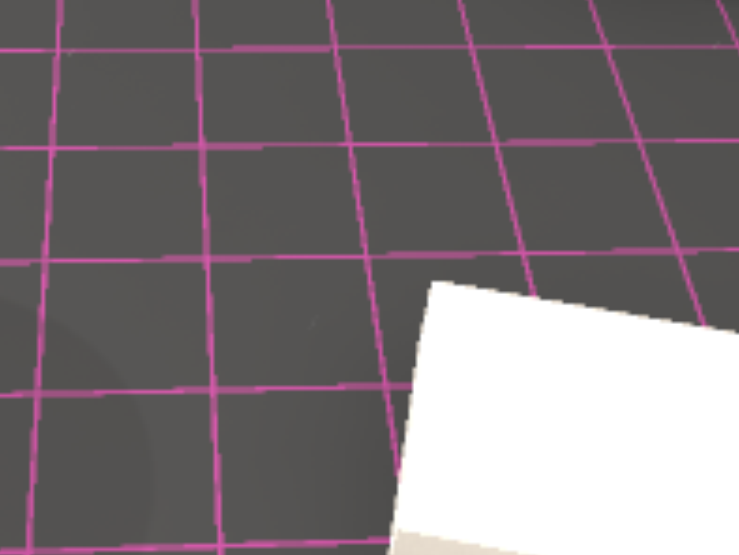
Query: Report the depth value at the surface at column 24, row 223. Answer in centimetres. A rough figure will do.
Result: 32
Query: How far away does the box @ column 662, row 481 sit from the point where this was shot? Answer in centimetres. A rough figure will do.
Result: 26
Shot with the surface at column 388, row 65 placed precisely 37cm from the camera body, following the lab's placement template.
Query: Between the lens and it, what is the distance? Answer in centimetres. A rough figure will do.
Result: 37
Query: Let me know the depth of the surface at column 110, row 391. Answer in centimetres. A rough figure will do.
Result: 29
